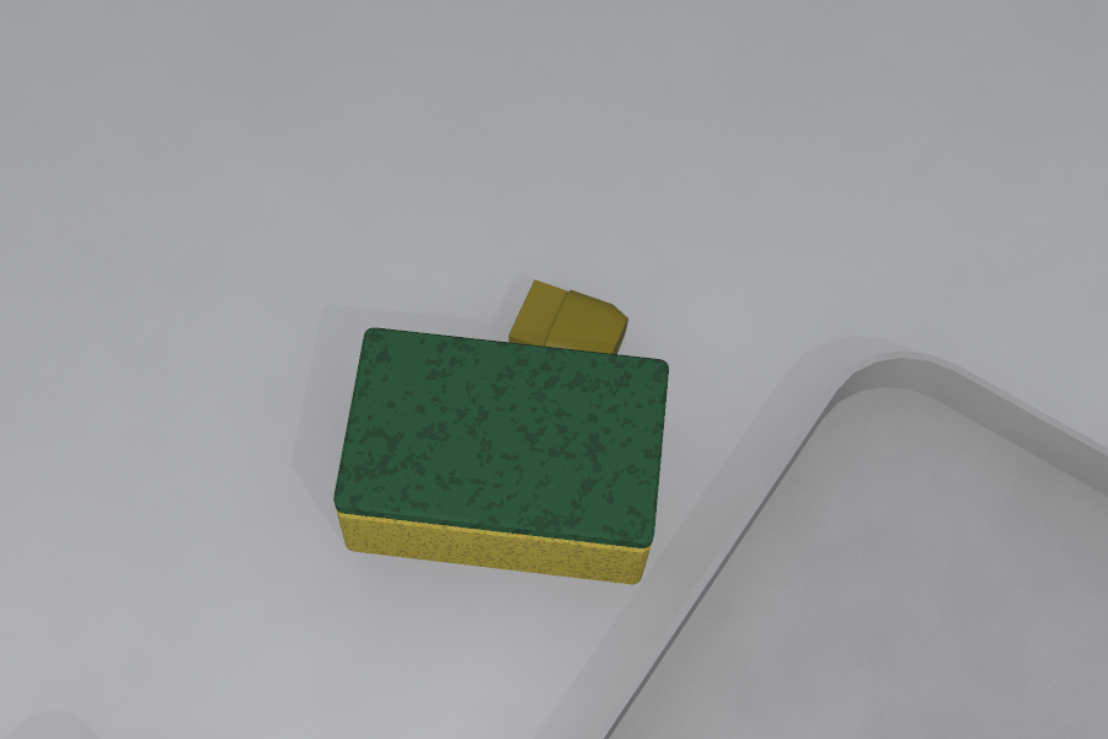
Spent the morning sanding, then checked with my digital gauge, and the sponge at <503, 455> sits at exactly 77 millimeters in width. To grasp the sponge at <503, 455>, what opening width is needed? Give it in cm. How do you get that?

True size = 7.7 cm (given)
Answer: 7.7 cm
